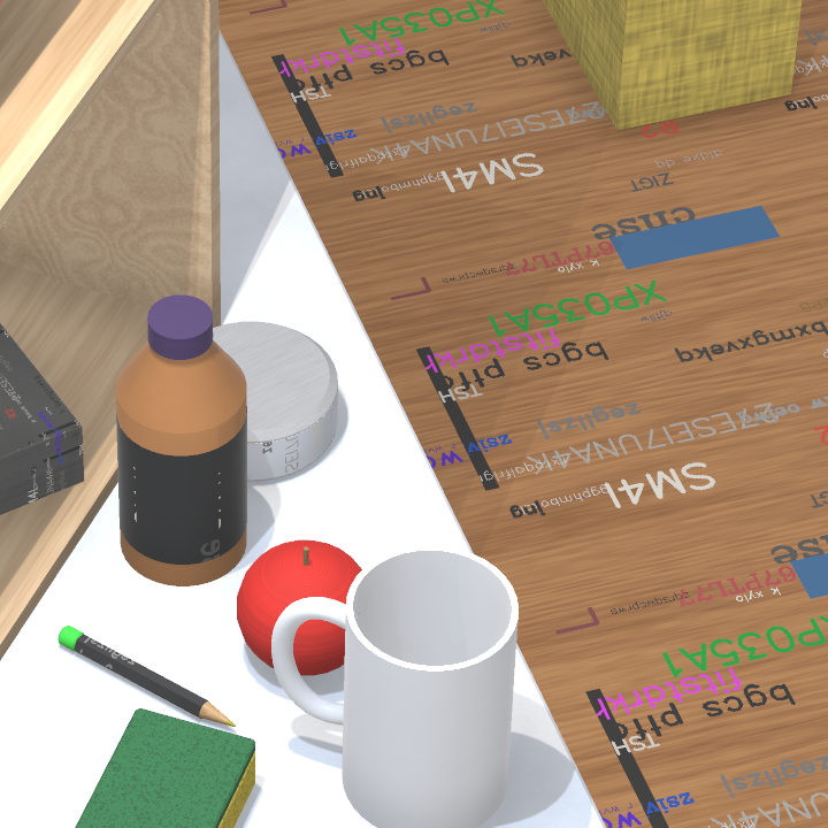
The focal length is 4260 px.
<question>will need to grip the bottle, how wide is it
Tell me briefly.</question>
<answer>Somewhere near 0.06 m.</answer>
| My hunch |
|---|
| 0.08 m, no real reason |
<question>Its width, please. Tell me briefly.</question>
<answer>That'd be about 0.06 m.</answer>
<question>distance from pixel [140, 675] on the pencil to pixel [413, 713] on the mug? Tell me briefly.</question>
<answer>About 0.17 m apart.</answer>
